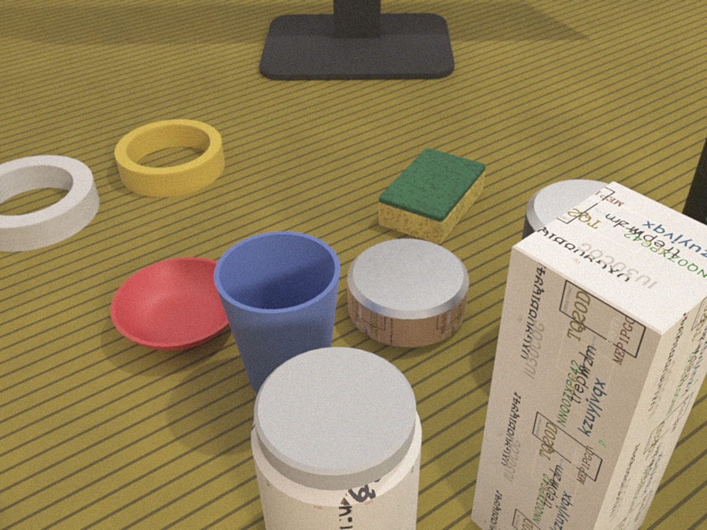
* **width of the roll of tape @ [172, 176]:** 9.2 centimeters
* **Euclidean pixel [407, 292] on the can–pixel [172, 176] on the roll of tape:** 25.8 centimeters
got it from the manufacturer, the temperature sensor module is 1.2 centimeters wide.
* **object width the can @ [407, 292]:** 8.1 centimeters
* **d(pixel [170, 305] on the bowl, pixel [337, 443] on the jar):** 26.2 centimeters
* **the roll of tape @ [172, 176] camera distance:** 64.4 centimeters
